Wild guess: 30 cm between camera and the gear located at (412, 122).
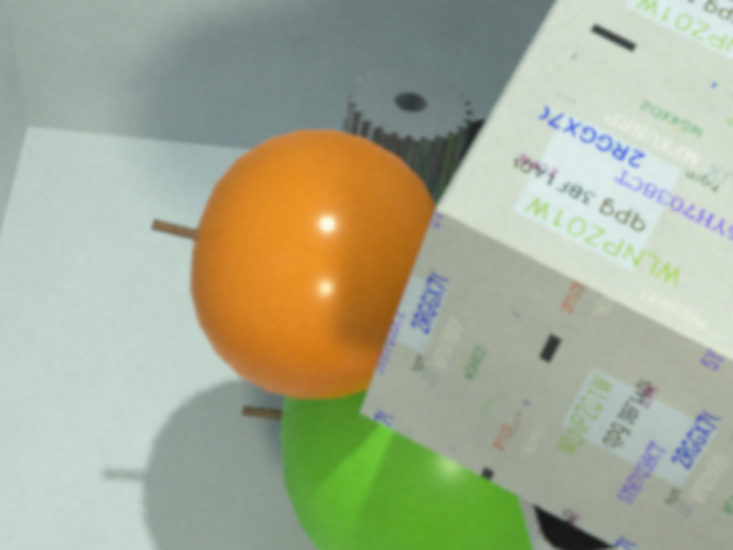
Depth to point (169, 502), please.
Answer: 56.4 cm
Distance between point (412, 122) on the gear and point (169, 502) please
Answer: 12.8 cm
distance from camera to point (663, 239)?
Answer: 36.1 cm
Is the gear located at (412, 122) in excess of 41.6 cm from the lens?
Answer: Yes
